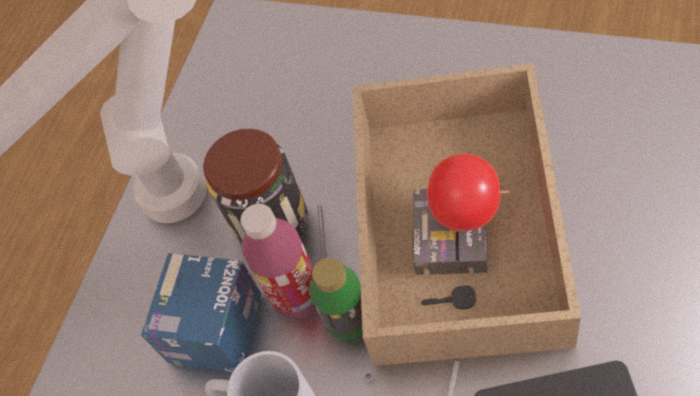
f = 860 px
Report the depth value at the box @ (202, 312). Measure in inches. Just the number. 33
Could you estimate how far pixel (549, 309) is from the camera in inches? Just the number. 33.9
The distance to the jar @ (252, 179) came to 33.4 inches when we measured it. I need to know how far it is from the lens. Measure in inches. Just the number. 33.4
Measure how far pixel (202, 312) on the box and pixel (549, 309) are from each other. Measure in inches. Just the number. 13.6
